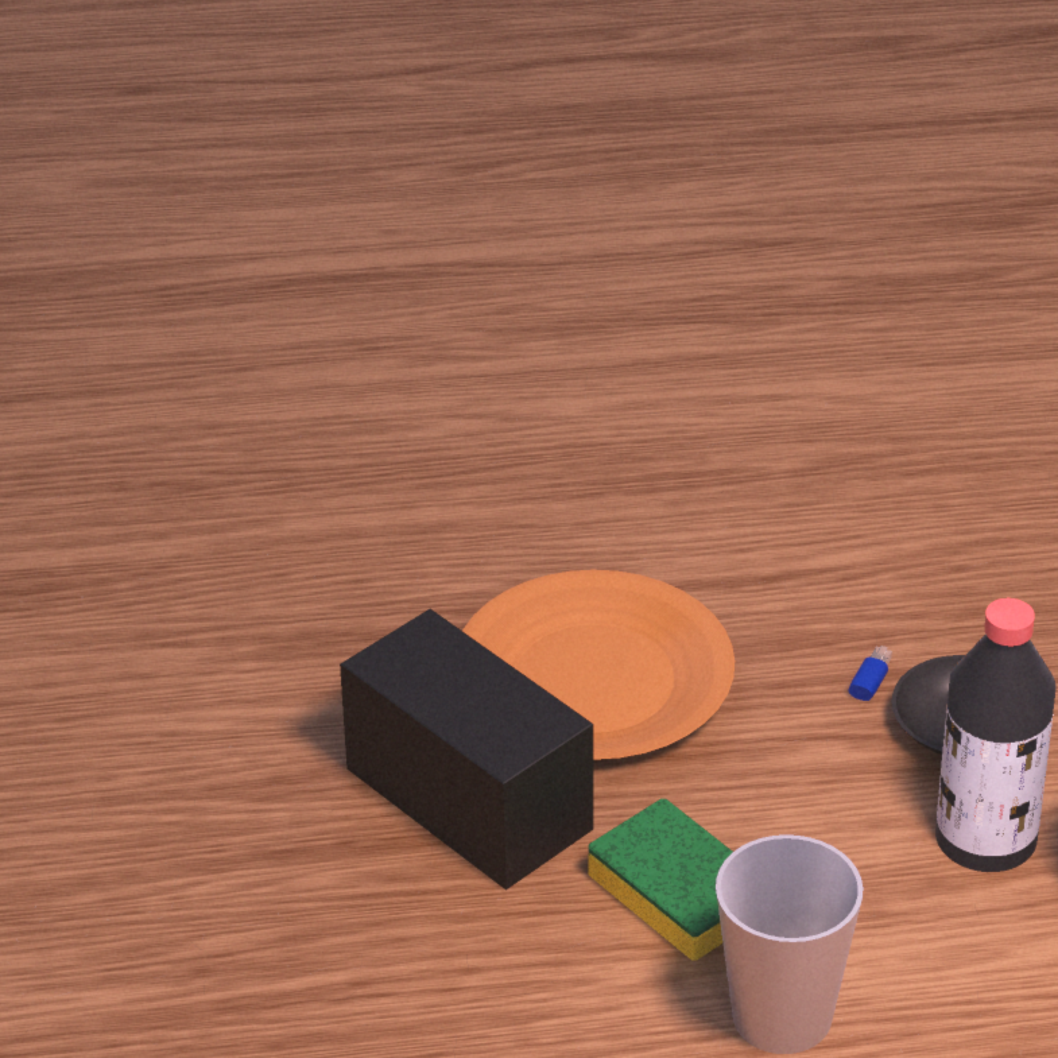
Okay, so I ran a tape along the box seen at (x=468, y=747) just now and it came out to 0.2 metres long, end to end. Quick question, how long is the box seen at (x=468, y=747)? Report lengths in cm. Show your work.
Physical size = 20.0 cm (your figure)
There's nothing to calculate: the length is 20.0 cm.
